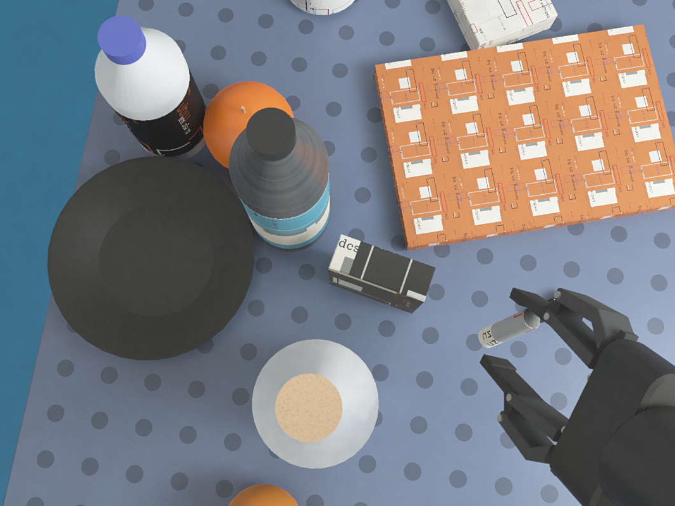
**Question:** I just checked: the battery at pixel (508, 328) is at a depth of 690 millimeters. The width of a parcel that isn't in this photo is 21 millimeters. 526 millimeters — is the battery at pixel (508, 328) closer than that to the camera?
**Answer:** Nope

